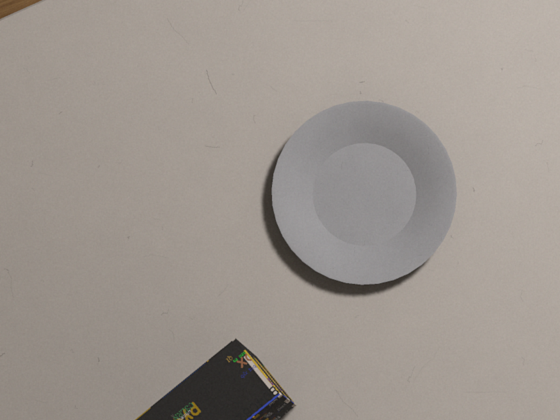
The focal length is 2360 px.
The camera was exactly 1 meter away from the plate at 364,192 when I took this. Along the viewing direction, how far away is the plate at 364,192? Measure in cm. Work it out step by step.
Depth: about 100.0 cm (from the question)
So the depth is 100.0 cm.
